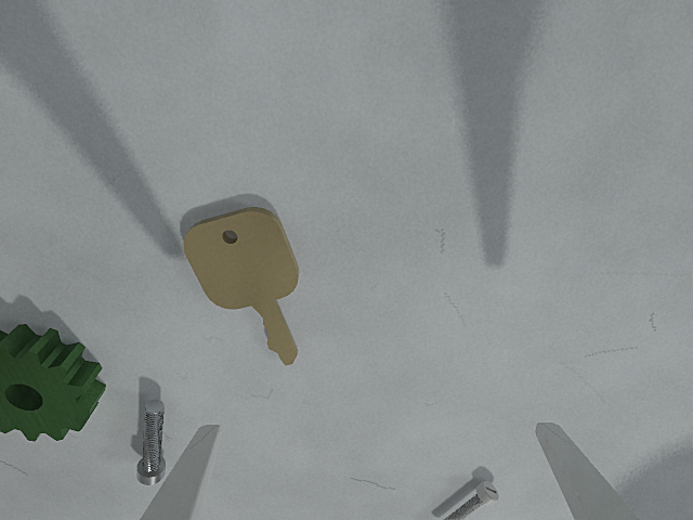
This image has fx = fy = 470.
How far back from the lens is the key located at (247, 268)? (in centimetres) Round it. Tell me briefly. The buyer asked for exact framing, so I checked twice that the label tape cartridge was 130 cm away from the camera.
About 13 cm.
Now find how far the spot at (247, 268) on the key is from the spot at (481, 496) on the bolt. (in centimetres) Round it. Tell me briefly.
Close to 12 cm.
